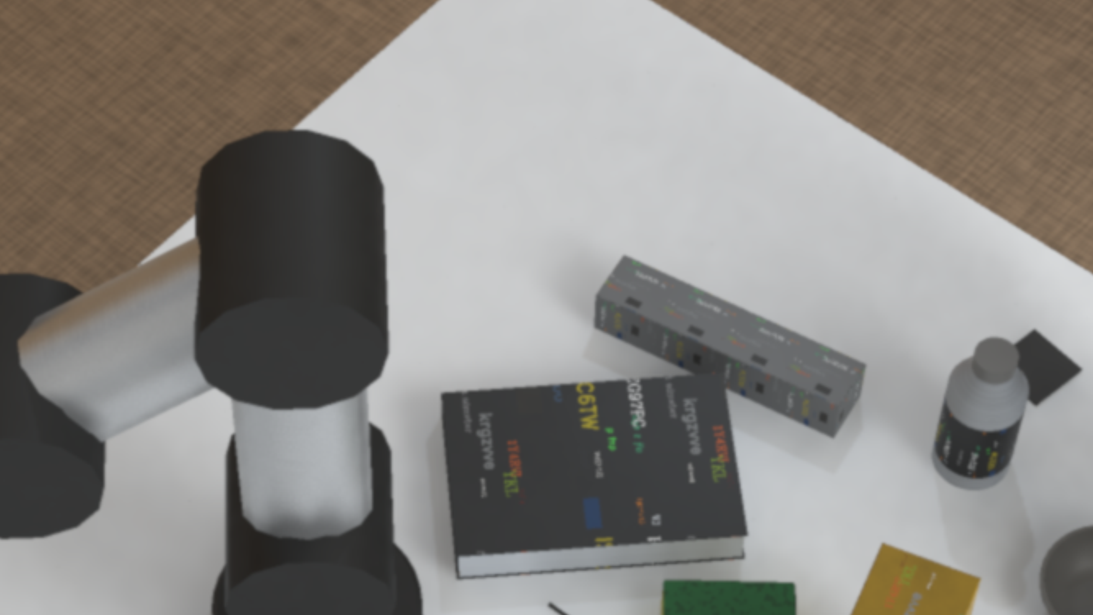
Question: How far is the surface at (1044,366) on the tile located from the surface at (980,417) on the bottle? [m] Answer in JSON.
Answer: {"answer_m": 0.15}

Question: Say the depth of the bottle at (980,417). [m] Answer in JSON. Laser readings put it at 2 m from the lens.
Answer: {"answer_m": 2}

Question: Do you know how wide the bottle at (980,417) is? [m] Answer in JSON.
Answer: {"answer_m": 0.05}

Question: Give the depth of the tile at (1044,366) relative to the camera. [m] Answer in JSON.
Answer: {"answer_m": 2.12}

